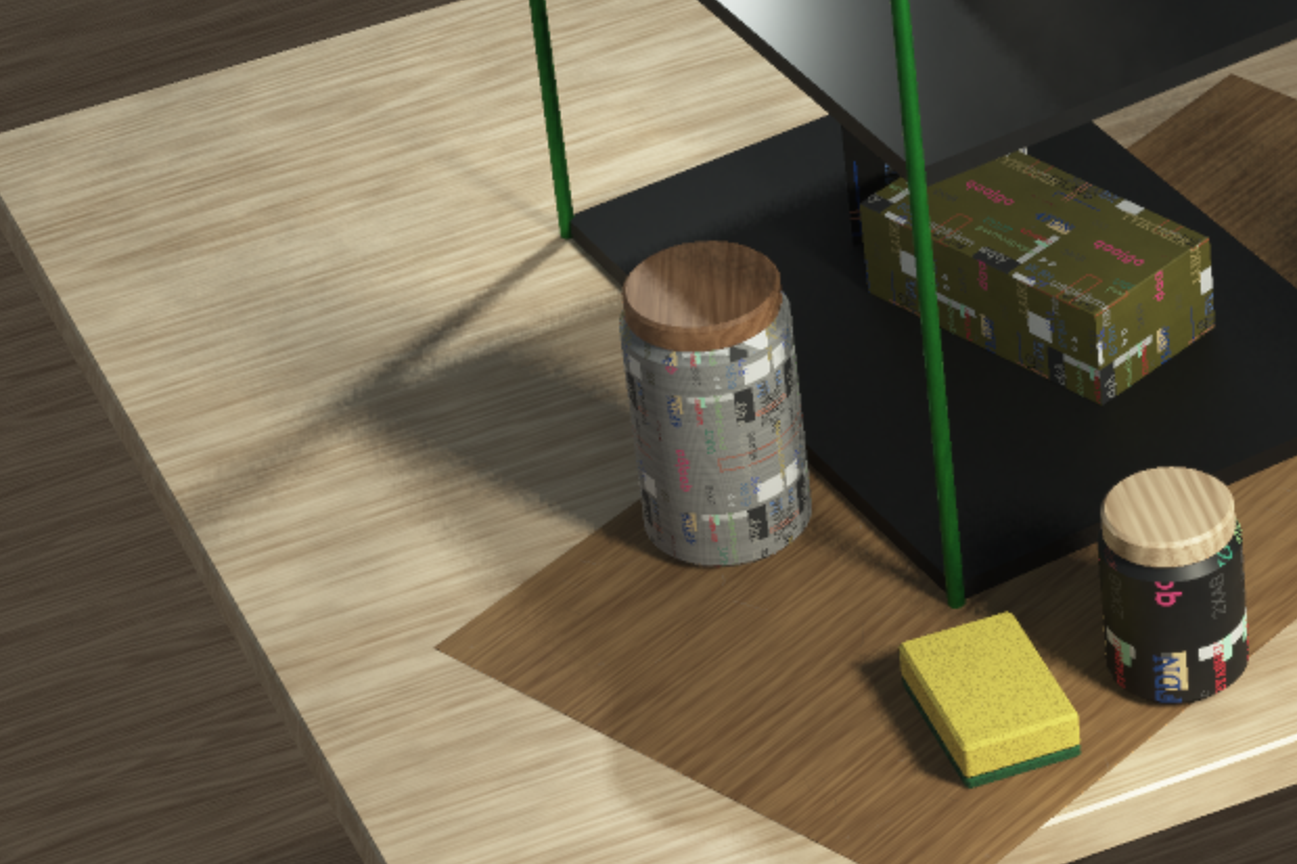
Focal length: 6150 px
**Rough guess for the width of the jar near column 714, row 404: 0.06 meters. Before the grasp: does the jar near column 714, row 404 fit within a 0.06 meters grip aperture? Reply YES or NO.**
NO.

